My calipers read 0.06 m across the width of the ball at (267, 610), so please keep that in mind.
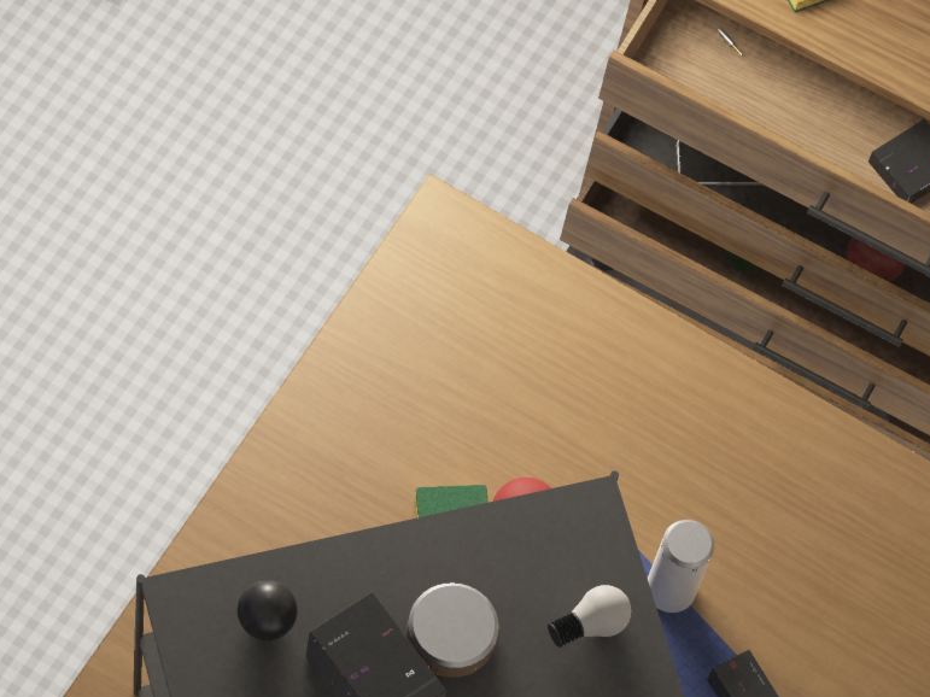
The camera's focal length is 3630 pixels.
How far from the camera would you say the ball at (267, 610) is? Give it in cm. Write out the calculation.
Physical size: about 6.0 cm (as stated)
Endpoints: (238, 610), (297, 610)
Size in the image = 297 - 238 = 59 px
Distance from the camera = focal length * physical size / size in the image = 3630 * 6.0 / 59 = 369.2 cm
